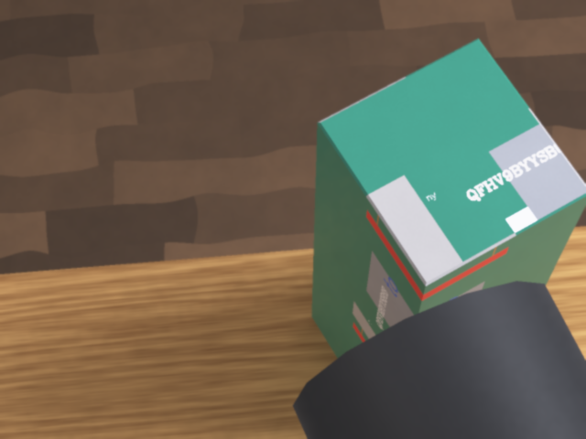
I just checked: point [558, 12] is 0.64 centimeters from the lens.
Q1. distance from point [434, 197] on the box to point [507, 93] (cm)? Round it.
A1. 5 centimeters

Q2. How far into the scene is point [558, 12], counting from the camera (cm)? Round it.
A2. That 0.64 centimeters doesn't fit this picture. I'd estimate 175 centimeters.

